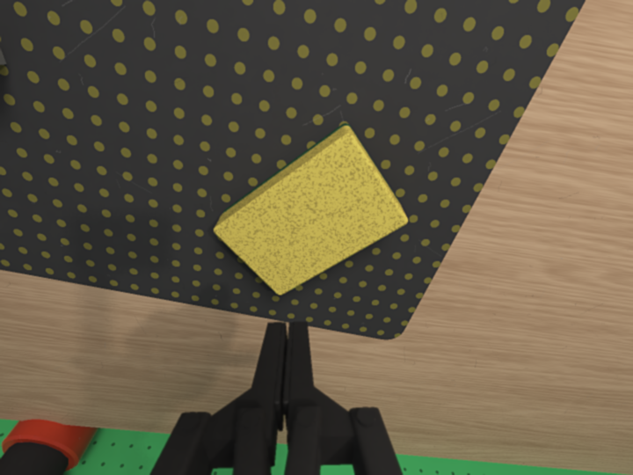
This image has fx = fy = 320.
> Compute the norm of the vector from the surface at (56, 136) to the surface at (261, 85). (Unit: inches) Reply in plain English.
Straight-line distance, the surface at (56, 136) to the surface at (261, 85): 5.7 inches.
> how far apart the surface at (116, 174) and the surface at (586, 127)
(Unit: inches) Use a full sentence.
A straight line from the surface at (116, 174) to the surface at (586, 127) would be 12.7 inches long.
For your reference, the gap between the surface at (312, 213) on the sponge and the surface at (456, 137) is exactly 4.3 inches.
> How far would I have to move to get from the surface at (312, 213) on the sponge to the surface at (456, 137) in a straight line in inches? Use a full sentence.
The Euclidean distance from the surface at (312, 213) on the sponge to the surface at (456, 137) measures 4.3 inches.
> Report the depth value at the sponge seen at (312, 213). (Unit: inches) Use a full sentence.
In camera coordinates, the sponge seen at (312, 213) has a depth of 8.4 inches.
